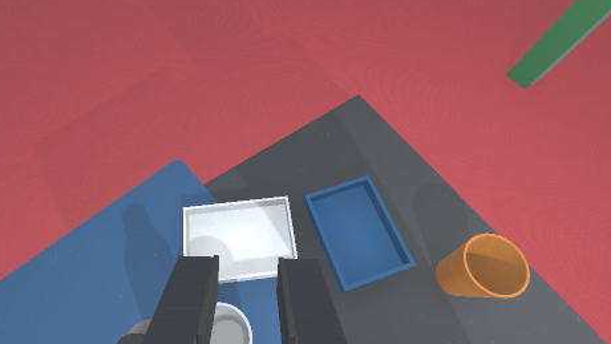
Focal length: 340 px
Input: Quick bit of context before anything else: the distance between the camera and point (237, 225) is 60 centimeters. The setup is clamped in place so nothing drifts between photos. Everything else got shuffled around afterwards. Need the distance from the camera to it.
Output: 60 centimeters
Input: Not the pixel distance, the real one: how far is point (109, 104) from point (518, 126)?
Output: 235 centimeters
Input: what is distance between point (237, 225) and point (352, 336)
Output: 26.2 centimeters
